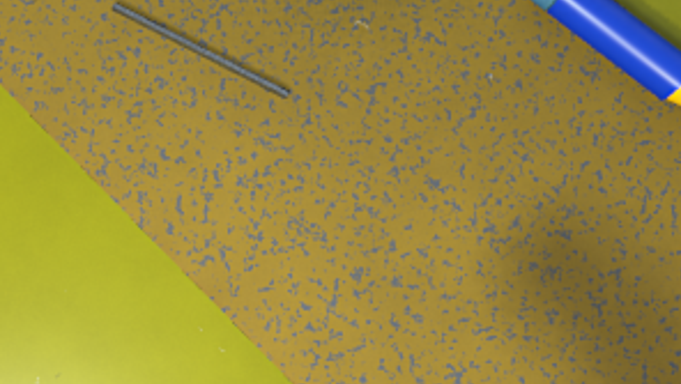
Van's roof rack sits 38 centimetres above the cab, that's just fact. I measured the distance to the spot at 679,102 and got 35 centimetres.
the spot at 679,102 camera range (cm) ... 35
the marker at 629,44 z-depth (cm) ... 34.5
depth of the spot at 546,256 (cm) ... 33.6
